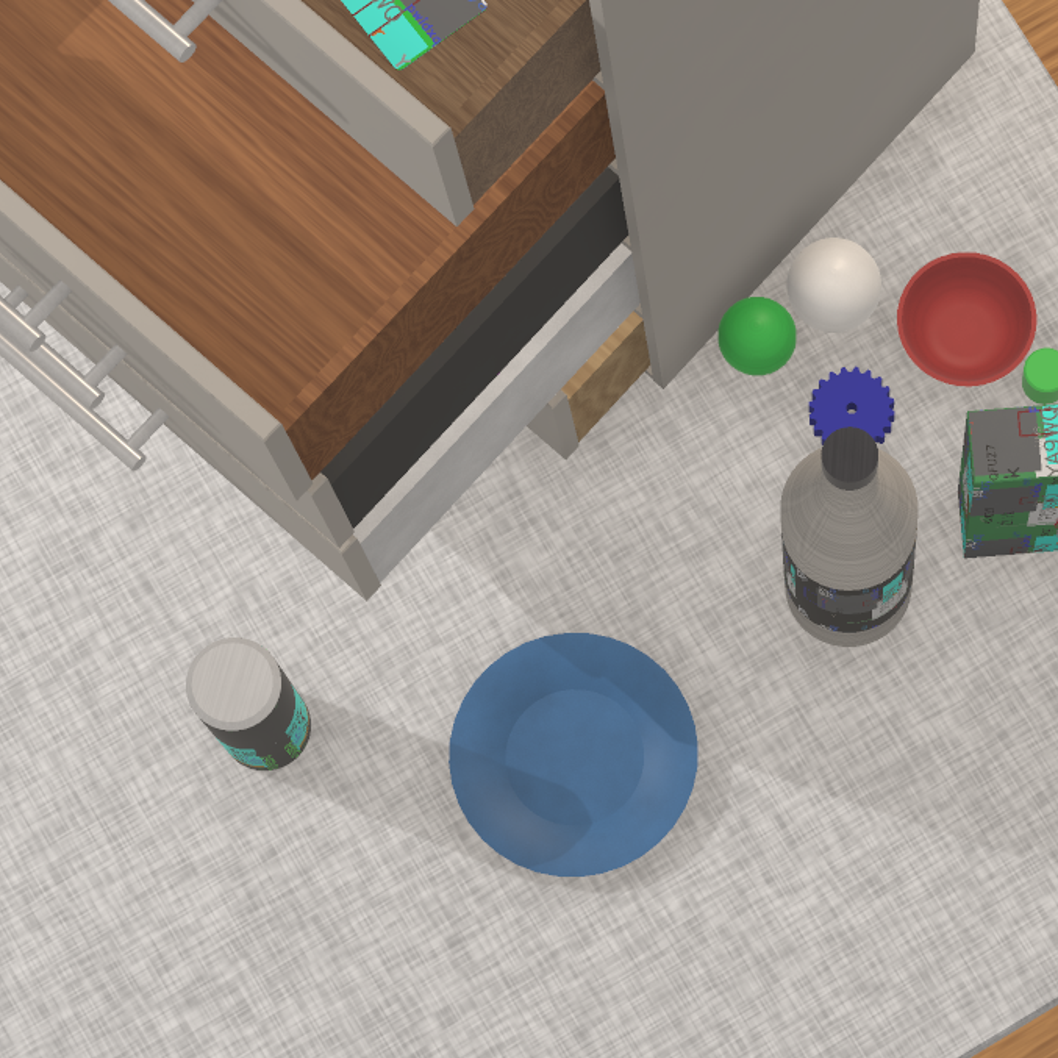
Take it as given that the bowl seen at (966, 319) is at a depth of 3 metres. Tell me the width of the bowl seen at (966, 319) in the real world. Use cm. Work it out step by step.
Depth = 300.0 cm (from the question)
Opposite edges: (897, 318), (1035, 318)
Apparent span = 1035 − 897 = 138 px
Focal length ≈ 3880 px
Real span = depth × apparent span / focal length = 300.0 × 138 / 3880 = 10.7 cm
